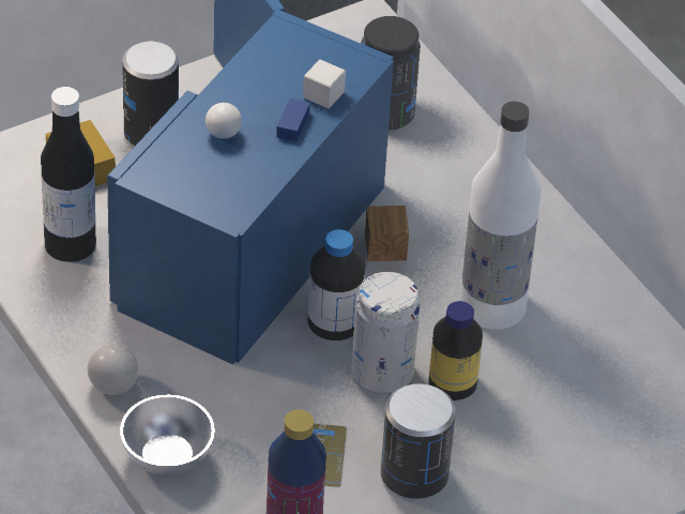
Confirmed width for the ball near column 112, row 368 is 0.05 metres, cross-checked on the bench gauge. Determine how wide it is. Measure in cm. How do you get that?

Physical span = 5.0 cm (as stated)
Answer: 5.0 cm
